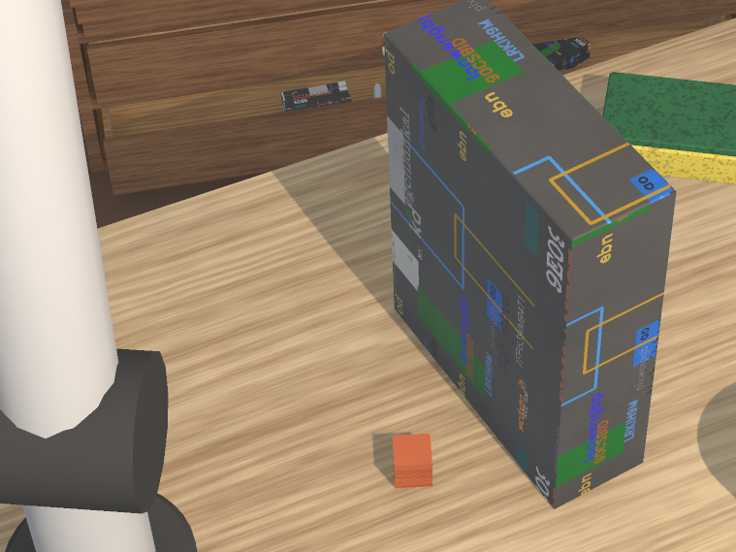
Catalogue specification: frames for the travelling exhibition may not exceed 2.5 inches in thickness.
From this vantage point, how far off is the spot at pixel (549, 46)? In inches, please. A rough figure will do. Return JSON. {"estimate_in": 103}
